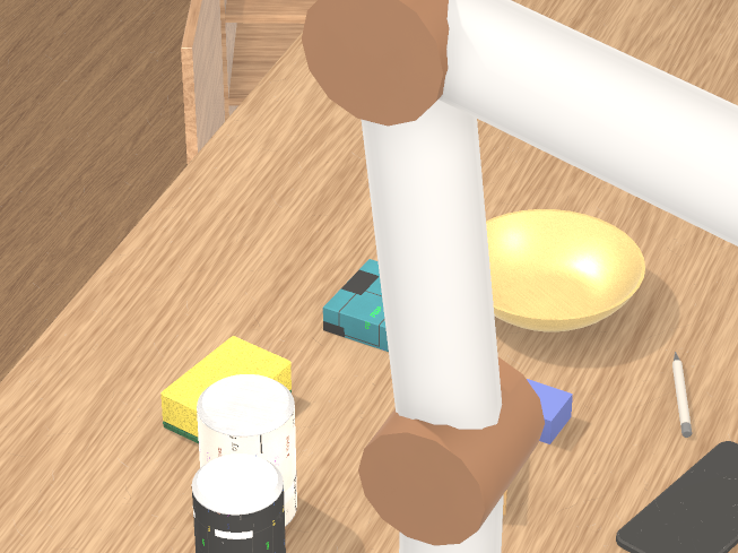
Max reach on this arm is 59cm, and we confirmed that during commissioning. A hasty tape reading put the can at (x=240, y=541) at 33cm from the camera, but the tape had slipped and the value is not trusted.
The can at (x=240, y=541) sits 174cm from the camera.
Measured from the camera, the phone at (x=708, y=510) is 189cm away.
